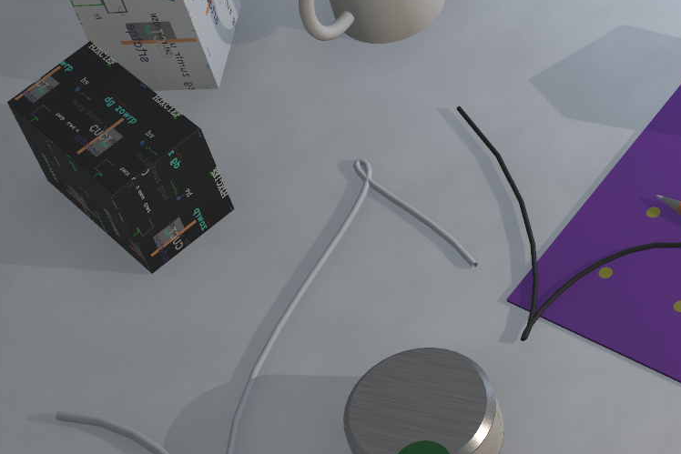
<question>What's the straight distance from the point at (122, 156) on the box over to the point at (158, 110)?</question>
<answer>Straight line: 39 mm.</answer>
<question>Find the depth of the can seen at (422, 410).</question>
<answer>Estimated at 1106 mm.</answer>
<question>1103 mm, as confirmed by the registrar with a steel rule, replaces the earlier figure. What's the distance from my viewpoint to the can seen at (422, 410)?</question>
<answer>Based on your figure, 1103 mm.</answer>
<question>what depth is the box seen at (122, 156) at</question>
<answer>It's 1219 mm away.</answer>
